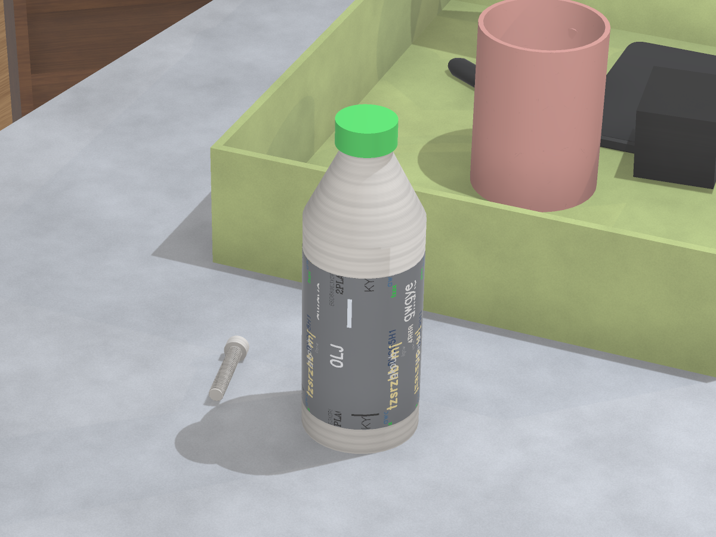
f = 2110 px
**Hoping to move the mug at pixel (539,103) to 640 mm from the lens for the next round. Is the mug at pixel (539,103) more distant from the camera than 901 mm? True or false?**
True

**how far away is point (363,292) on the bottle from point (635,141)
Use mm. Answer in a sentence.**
Point (363,292) on the bottle and point (635,141) are 331 mm apart.

